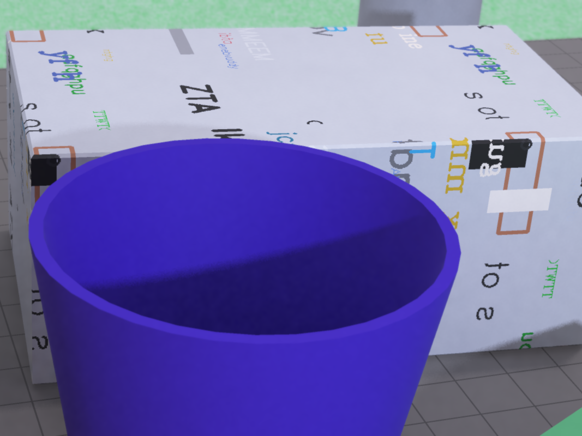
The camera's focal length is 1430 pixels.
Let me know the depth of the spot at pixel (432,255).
0.31m

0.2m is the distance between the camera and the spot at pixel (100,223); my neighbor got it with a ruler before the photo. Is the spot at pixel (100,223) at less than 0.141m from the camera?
nope

